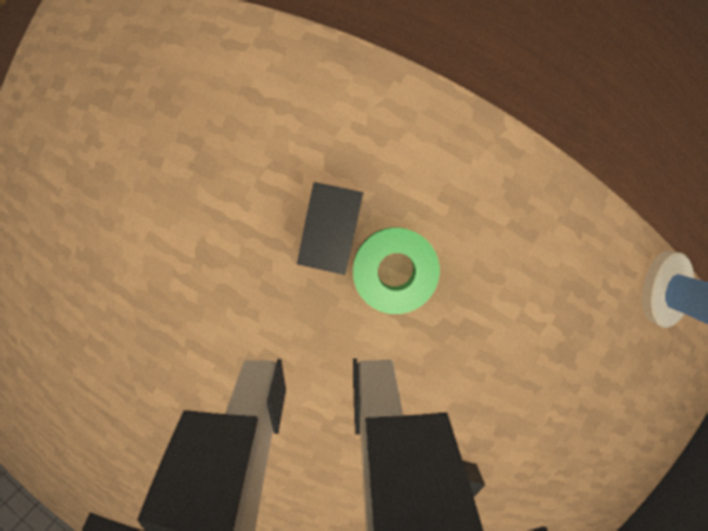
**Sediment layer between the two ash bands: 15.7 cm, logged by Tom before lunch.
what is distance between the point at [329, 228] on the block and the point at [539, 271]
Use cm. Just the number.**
20.2

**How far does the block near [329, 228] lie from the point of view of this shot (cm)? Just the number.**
25.7

